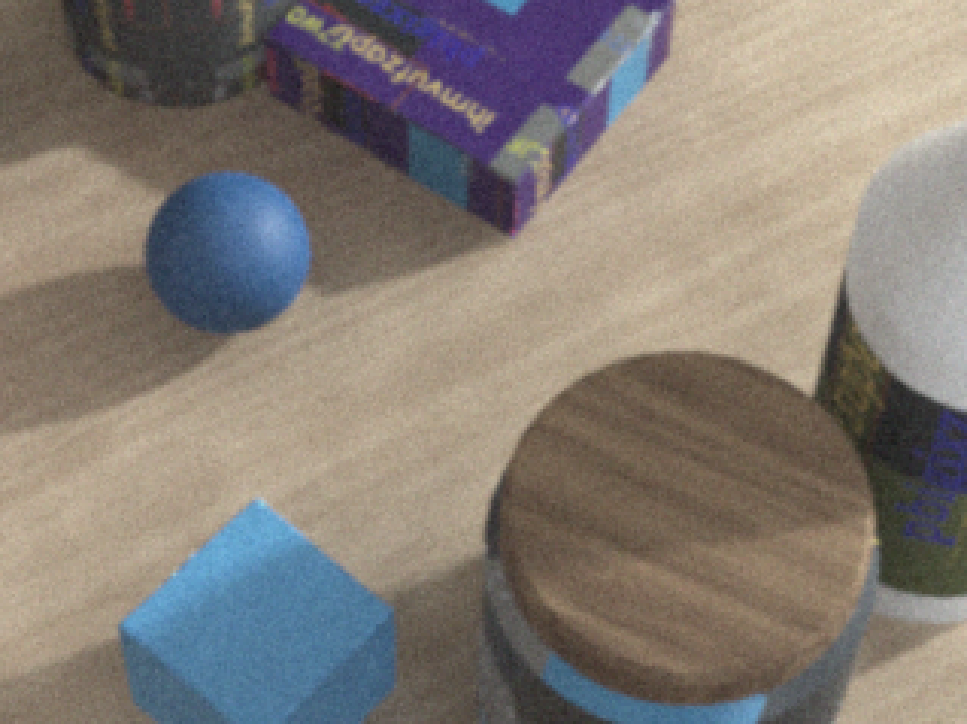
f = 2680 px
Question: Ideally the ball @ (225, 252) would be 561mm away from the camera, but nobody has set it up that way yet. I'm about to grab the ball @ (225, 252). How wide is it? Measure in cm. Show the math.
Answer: Distance from the camera ≈ 69.1 cm
Edges: (168, 311), (284, 195)
Size in the image = √((284 - 168)² + (311 - 195)²) = 164 px
Actual size = distance from the camera × size in the image / focal length = 69.1 × 164 / 2680 = 4.2 cm
